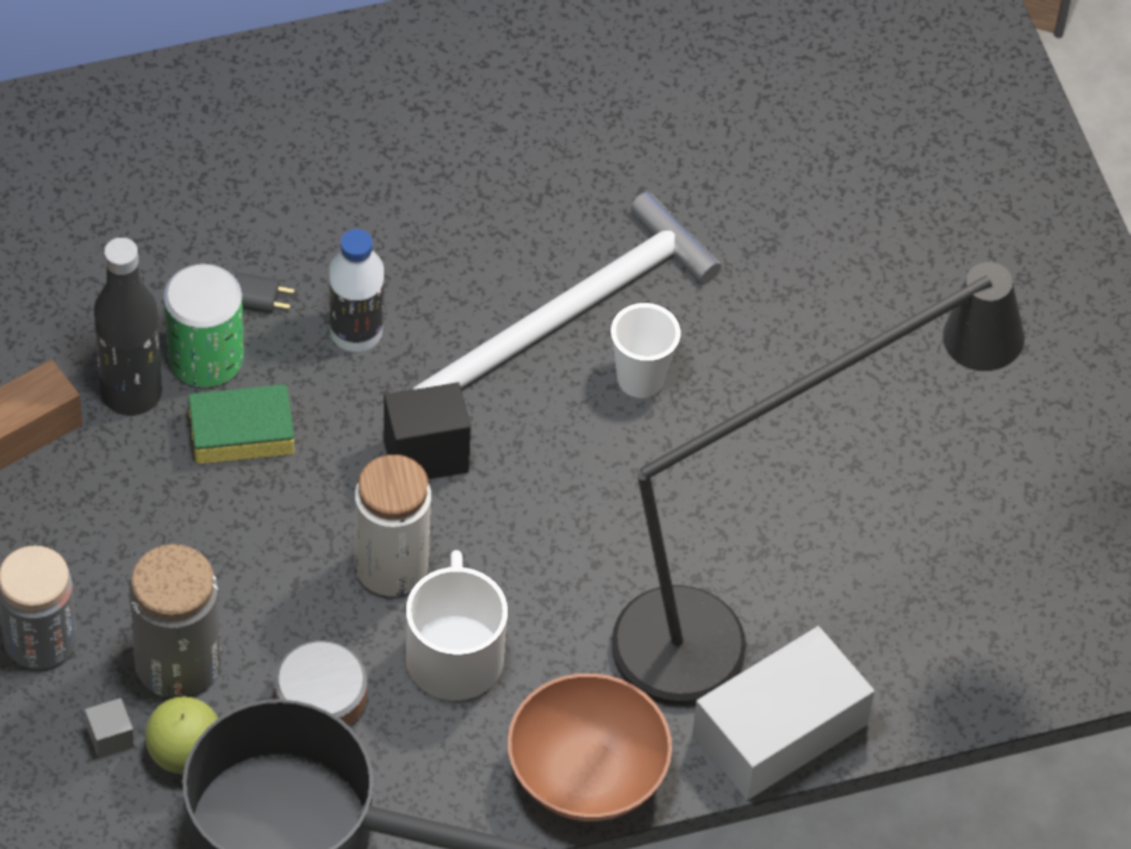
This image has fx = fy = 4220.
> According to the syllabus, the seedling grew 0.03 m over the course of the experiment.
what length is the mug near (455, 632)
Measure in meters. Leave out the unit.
0.13
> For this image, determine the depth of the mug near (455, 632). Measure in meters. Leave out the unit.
3.97
